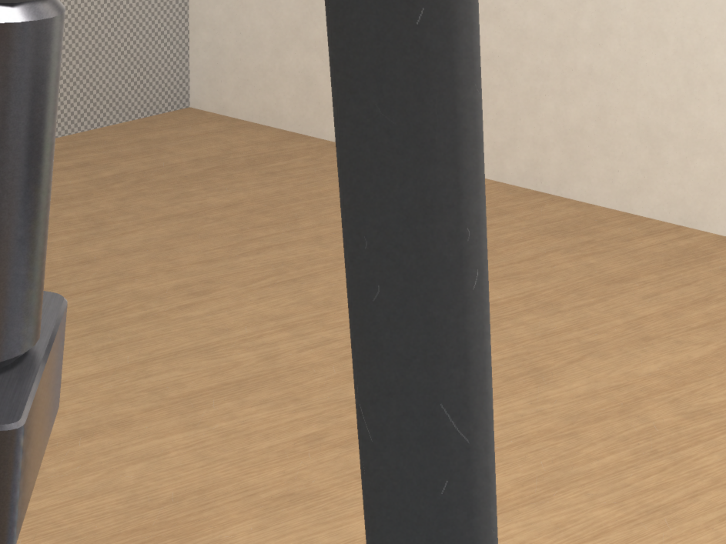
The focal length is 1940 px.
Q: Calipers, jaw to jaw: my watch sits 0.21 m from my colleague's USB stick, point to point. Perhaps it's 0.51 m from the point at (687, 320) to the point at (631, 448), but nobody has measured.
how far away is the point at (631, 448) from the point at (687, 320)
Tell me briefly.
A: roughly 0.65 m
